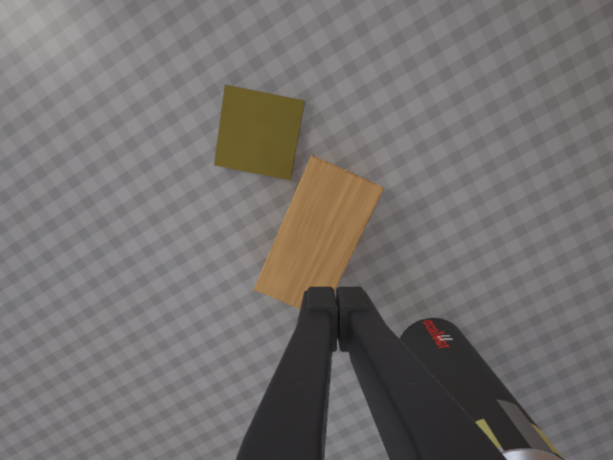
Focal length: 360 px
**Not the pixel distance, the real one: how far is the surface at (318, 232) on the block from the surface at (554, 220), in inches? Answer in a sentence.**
My estimate is 6.9in.

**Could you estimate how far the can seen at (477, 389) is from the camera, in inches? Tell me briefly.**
Approximately 7.5in.

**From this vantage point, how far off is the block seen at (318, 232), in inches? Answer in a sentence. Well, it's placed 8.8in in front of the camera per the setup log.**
It's 8.8in away.

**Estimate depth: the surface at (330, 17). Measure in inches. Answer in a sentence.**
It's 9.3in away.

